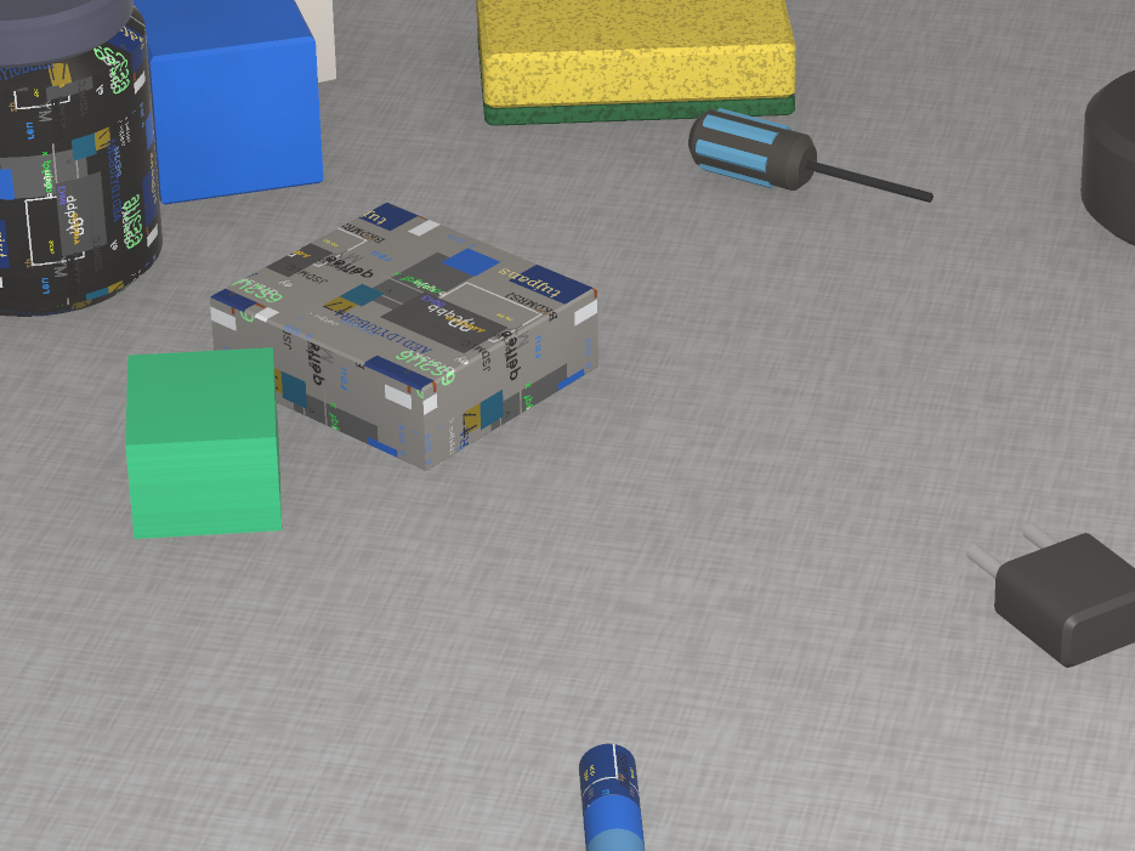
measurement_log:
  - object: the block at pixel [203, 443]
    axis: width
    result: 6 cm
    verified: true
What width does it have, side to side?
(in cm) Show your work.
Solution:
Physical size = 6.0 cm (from the question)
No estimate is needed, so the answer is 6.0 cm.
